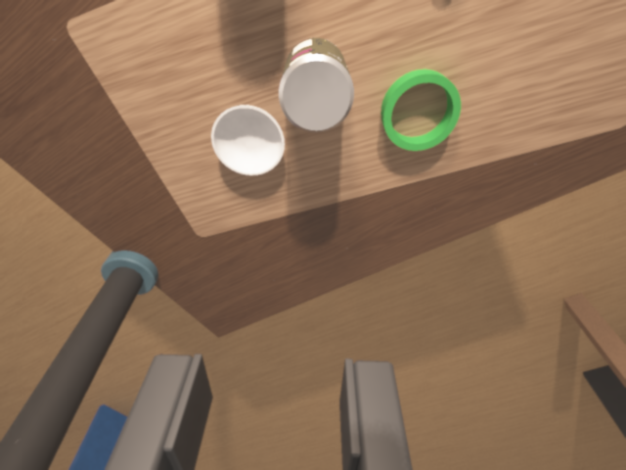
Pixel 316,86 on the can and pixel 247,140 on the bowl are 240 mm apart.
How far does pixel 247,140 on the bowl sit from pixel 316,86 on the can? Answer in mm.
240

